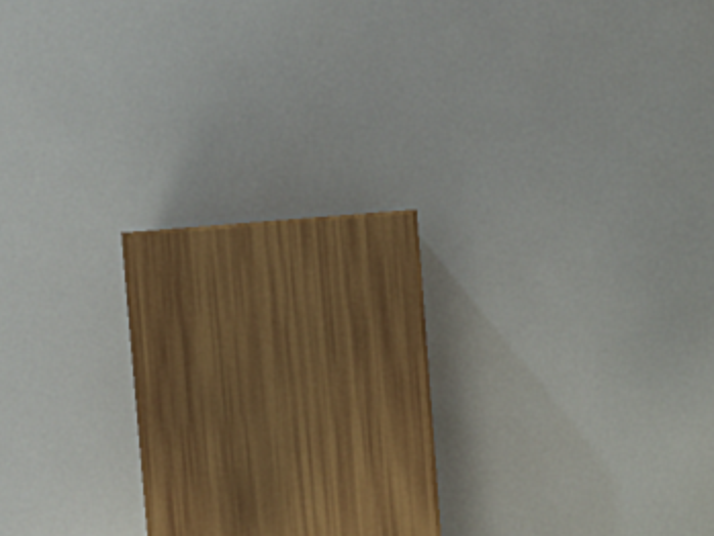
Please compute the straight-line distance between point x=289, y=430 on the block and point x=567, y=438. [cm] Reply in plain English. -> About 5.4 cm.
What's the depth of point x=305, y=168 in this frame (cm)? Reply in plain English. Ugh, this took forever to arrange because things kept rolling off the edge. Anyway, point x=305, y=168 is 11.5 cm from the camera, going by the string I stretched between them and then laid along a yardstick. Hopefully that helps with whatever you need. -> It's 11.5 cm away.
